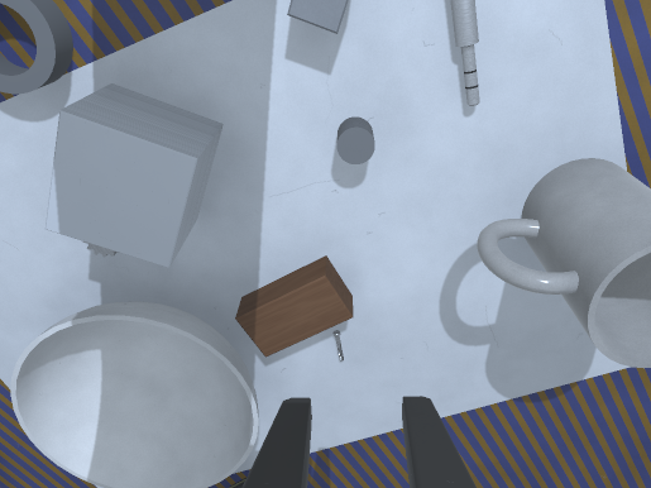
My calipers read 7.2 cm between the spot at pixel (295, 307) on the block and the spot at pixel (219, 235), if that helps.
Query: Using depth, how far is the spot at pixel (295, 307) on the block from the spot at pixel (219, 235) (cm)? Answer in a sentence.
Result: I'll go with the given 7.2 cm.
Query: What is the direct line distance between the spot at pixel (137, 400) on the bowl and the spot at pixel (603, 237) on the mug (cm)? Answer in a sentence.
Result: I get 35.9 cm.
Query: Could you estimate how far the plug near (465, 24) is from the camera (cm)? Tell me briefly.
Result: 29.6 cm.
